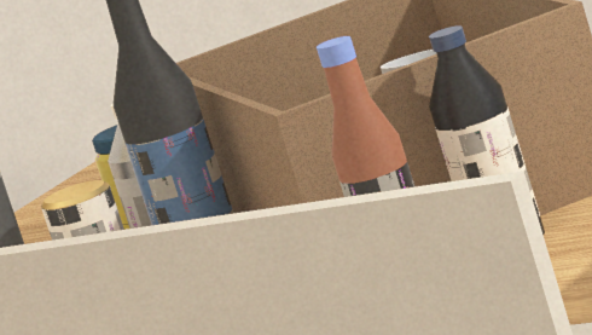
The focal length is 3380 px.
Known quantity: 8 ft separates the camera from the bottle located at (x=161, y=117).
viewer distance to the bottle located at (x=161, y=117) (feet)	8
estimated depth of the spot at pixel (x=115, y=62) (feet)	16
